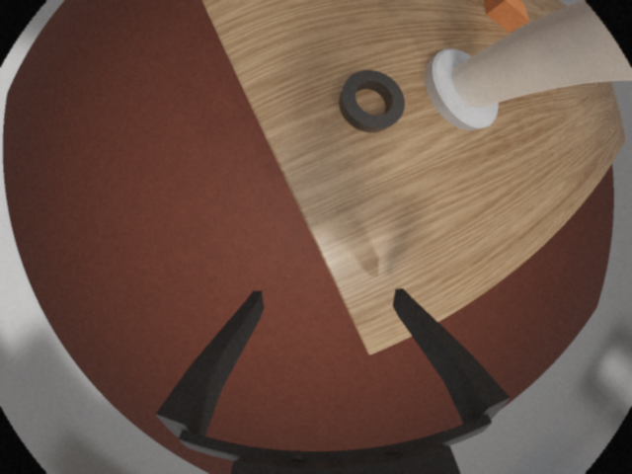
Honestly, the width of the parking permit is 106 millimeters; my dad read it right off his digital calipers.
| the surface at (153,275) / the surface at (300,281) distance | 969 millimeters |
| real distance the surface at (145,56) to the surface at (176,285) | 1554 millimeters |
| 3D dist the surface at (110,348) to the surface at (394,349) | 2631 millimeters |
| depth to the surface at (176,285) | 1184 millimeters |
